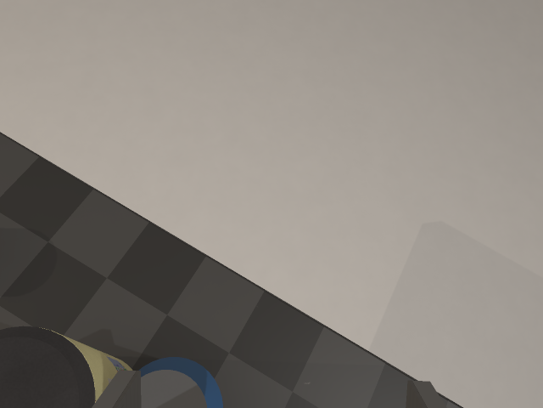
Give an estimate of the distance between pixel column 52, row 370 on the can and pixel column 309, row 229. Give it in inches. 41.2 in
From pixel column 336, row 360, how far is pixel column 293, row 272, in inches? 32.8 in
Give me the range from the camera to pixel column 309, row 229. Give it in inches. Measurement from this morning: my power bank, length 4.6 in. 46.2 in
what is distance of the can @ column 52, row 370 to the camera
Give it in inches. 5.6 in
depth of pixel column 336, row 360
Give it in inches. 11.3 in
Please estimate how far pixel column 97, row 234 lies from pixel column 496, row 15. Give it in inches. 70.9 in
